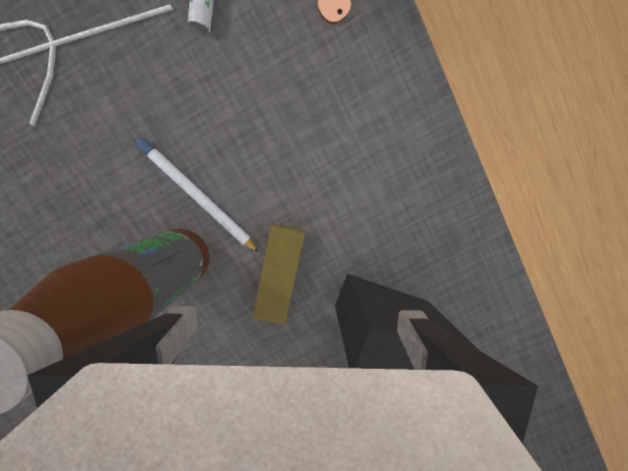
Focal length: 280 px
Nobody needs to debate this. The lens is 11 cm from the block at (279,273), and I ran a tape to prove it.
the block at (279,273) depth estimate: 11 cm.
